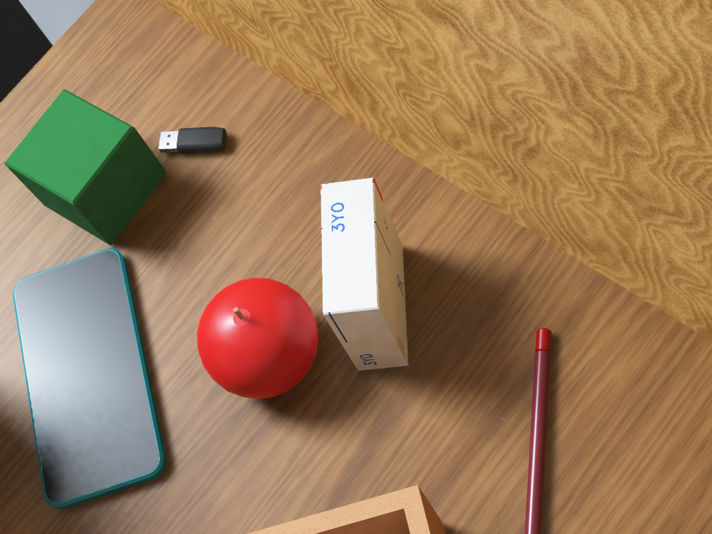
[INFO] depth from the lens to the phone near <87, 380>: 67.8 cm
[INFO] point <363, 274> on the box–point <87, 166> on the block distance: 18.6 cm
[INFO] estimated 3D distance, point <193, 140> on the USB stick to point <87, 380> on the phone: 15.4 cm
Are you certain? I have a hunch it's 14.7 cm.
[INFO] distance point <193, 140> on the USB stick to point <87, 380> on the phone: 15.4 cm
